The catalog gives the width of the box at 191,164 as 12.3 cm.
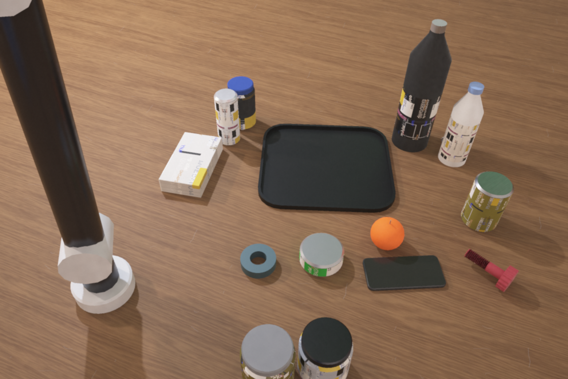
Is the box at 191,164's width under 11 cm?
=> No.
